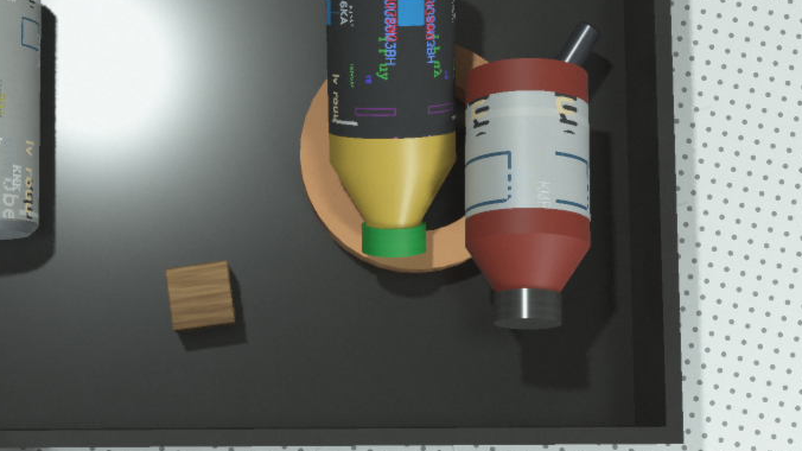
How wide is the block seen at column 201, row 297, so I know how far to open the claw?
3 cm

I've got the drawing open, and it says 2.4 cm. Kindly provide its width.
2.4 cm

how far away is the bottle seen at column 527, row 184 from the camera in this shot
59.7 cm

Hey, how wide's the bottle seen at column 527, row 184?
4.3 cm

